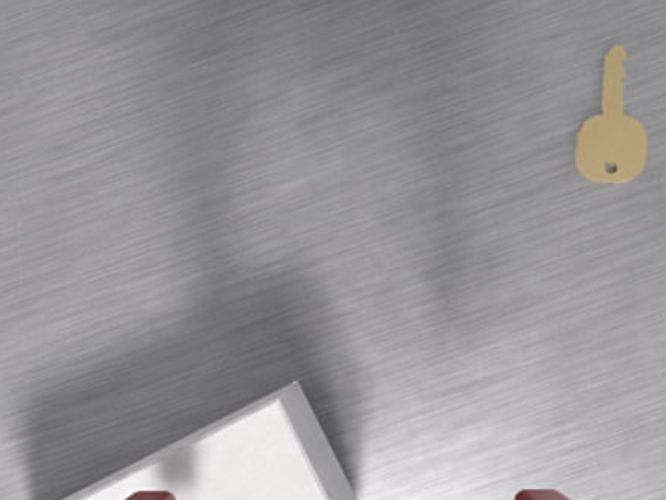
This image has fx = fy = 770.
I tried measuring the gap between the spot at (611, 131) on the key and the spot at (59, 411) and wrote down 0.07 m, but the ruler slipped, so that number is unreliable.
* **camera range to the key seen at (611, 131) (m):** 0.24
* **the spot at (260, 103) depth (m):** 0.25
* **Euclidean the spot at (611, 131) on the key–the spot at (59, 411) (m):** 0.19
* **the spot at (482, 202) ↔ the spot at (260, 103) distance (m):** 0.08
